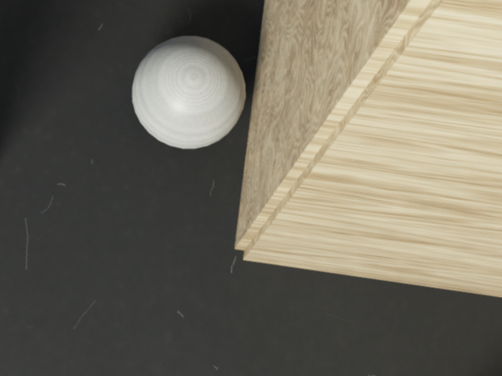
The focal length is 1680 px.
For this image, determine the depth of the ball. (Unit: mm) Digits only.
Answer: 572
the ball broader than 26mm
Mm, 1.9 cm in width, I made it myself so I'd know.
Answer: nope
